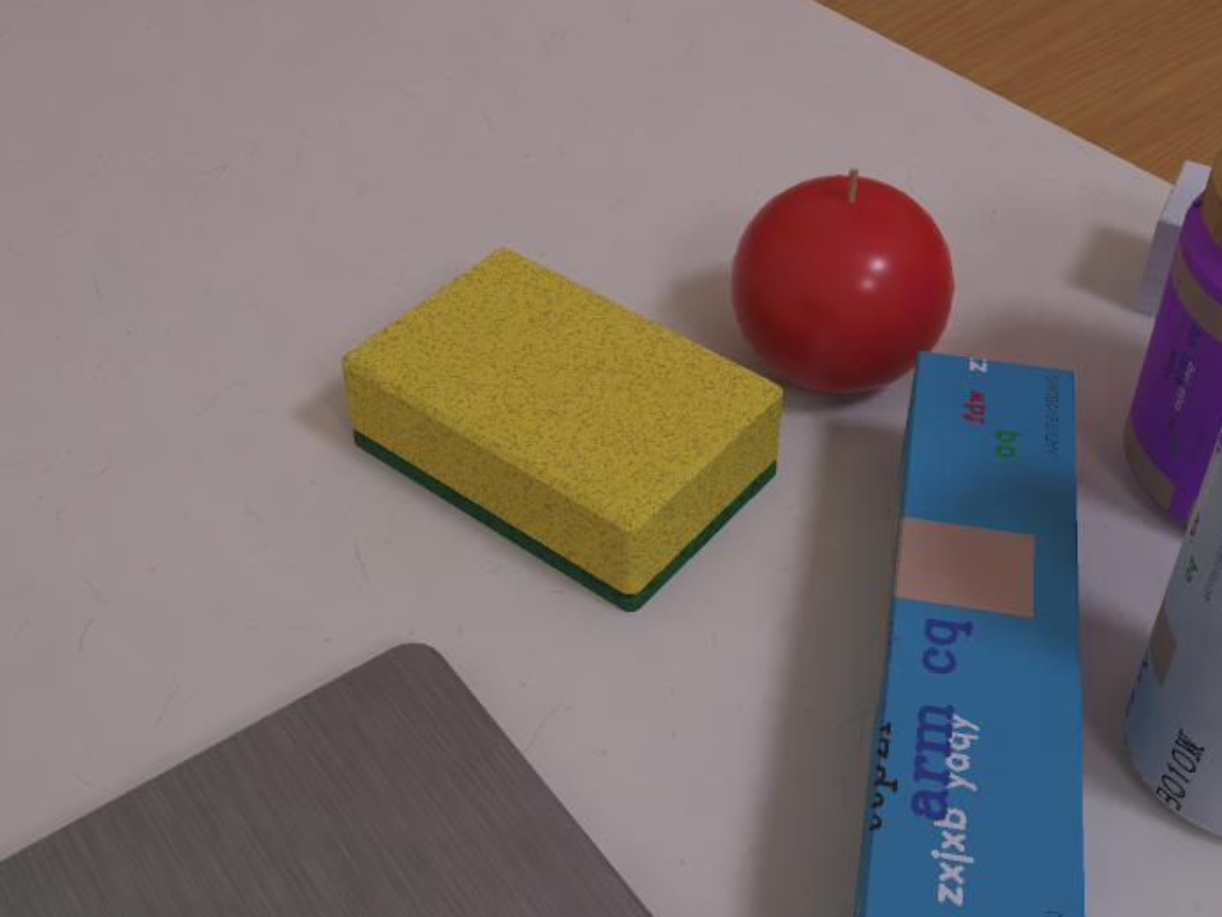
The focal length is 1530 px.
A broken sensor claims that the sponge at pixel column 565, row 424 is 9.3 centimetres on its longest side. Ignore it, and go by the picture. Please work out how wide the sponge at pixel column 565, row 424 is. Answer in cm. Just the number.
7.5
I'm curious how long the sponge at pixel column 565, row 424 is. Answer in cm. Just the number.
11.1
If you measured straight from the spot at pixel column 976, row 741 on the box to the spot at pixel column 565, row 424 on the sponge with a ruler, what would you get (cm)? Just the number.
14
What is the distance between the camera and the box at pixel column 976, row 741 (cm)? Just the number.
32.8
